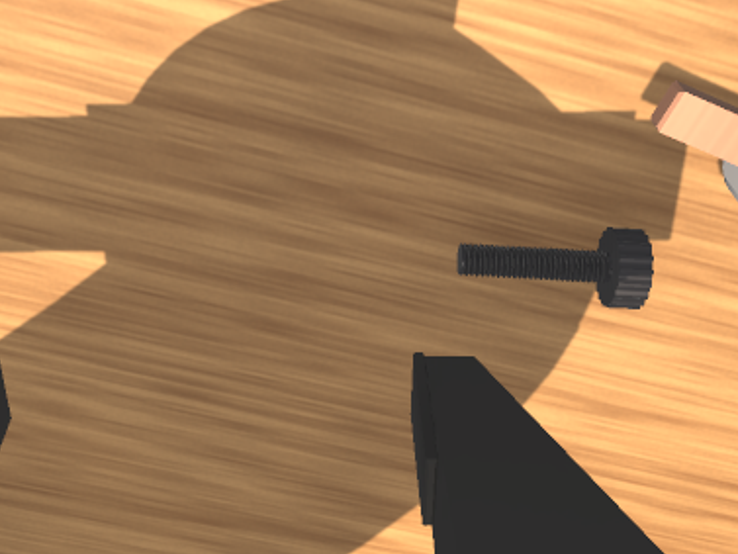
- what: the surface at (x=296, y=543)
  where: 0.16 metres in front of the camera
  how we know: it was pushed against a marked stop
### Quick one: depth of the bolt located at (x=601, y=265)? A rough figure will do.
~0.13 metres

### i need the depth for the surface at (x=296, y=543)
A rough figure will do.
0.16 metres

